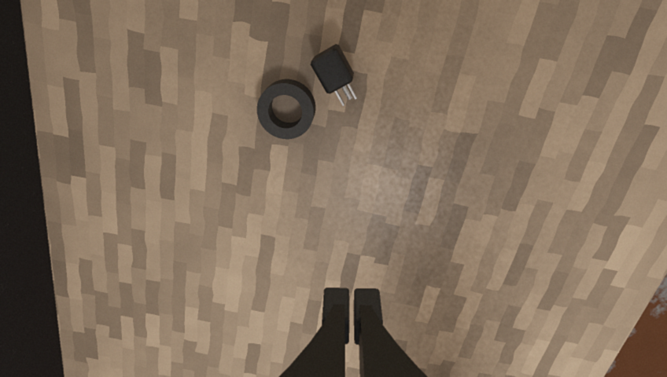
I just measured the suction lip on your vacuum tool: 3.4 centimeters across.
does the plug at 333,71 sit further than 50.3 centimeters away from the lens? No
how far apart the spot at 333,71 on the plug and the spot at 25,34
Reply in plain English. Around 29.7 centimeters.
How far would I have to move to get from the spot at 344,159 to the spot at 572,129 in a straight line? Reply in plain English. They're about 22 centimeters apart.
